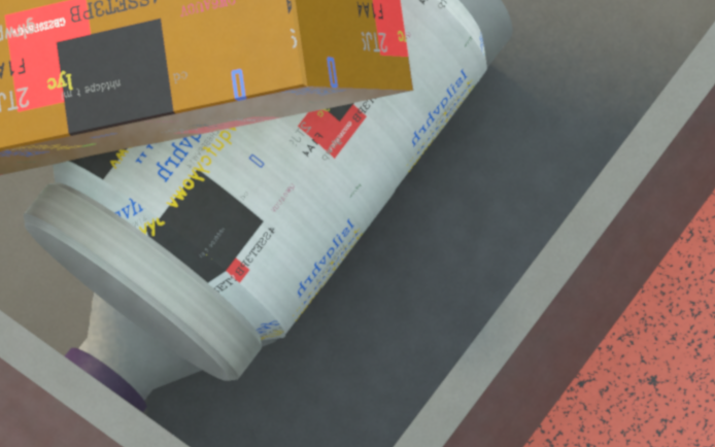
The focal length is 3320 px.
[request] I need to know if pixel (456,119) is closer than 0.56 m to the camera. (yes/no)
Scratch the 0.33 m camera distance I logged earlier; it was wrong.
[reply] No.
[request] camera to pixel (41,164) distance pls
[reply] 0.94 m.
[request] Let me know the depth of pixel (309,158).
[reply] 0.93 m.
